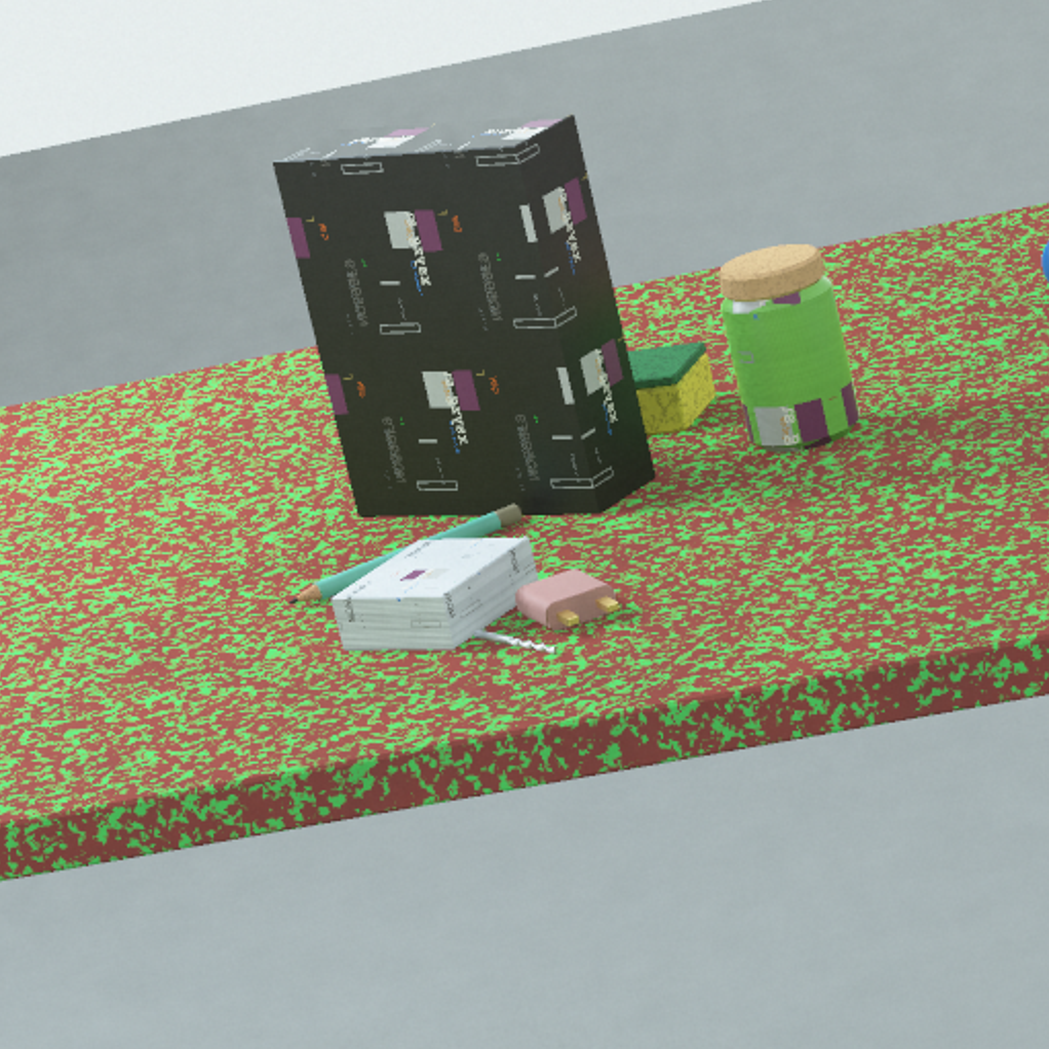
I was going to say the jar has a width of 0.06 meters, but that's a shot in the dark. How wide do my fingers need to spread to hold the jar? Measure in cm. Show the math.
Depth ≈ 306.0 cm
Endpoints: (734, 360), (842, 336)
Apparent span = √((842 - 734)² + (360 - 336)²) = 111 px
Focal length ≈ 5680 px
True span = depth × apparent span / focal length = 306.0 × 111 / 5680 = 6.0 cm
